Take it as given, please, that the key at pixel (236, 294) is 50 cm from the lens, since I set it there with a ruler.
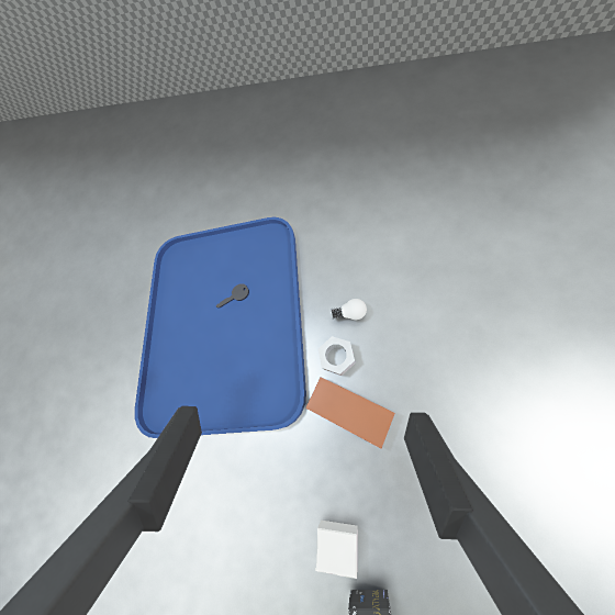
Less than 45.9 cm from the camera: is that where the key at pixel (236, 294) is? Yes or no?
no

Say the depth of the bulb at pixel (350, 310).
approximately 42.4 cm

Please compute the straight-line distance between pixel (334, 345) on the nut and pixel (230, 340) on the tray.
approximately 18.2 cm

